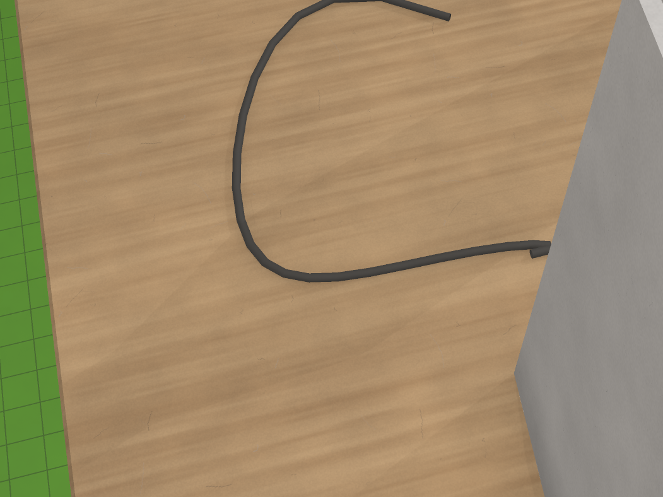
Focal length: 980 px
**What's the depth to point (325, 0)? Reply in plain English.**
The camera sees point (325, 0) at a depth of 51.4 cm.

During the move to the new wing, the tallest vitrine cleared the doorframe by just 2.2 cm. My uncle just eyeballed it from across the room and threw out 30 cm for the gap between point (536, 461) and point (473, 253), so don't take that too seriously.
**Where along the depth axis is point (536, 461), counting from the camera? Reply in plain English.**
Seen from the camera, point (536, 461) lies at a depth of 38.4 cm.

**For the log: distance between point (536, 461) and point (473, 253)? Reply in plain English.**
From point (536, 461) to point (473, 253) it is 9.7 cm.

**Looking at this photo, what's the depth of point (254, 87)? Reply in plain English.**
The z-distance from the camera to point (254, 87) is 48.7 cm.

